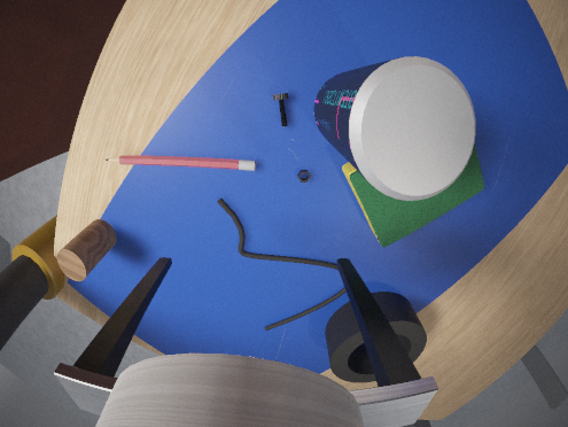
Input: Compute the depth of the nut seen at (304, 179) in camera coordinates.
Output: 23.9 cm or so.
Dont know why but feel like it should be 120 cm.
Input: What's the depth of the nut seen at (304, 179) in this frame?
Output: 23.9 cm.
